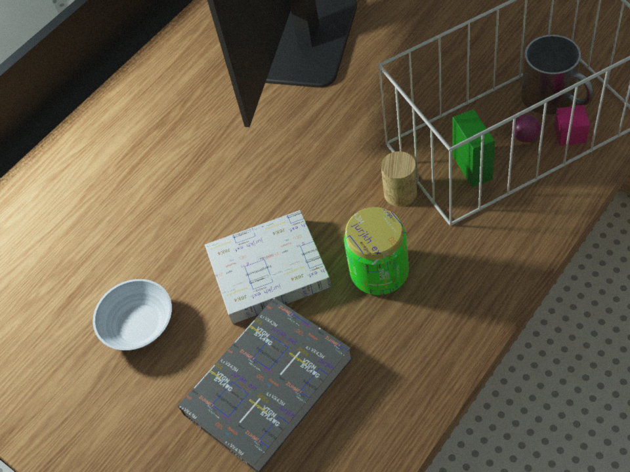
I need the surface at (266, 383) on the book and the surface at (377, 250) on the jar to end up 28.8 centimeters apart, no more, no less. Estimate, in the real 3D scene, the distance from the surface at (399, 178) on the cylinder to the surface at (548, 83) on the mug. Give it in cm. 28 centimeters.
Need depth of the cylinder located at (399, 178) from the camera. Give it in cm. 127.1 centimeters.
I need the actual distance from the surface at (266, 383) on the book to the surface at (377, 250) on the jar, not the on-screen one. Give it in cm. 22.6 centimeters.
